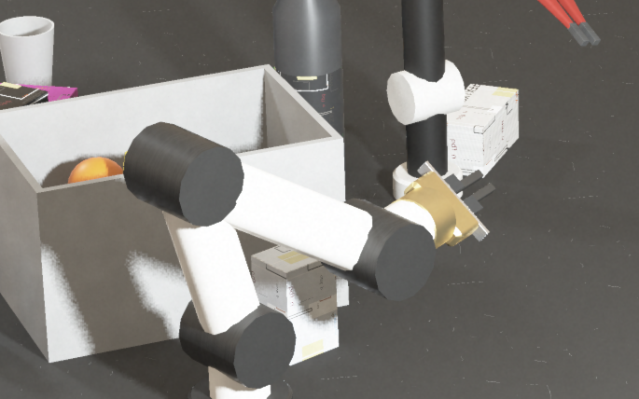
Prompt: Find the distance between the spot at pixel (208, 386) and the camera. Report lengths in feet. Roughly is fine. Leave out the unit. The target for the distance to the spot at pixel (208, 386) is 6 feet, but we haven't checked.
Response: 13

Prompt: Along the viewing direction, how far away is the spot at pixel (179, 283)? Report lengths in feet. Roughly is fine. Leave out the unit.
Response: 14

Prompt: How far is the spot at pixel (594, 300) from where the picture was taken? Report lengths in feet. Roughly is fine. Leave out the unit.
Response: 14

